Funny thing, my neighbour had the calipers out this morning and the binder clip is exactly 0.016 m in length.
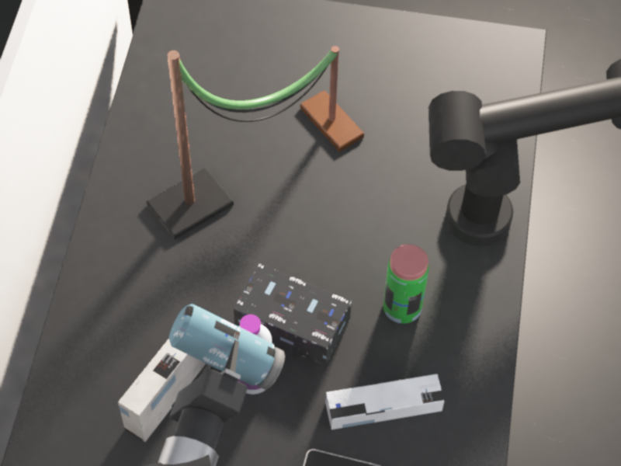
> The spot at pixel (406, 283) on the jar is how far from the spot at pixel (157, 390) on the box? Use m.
0.41
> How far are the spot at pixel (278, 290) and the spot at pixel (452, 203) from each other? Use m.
0.34
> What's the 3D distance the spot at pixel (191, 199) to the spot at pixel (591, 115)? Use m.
0.66
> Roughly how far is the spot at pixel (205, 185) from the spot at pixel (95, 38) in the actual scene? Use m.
0.38
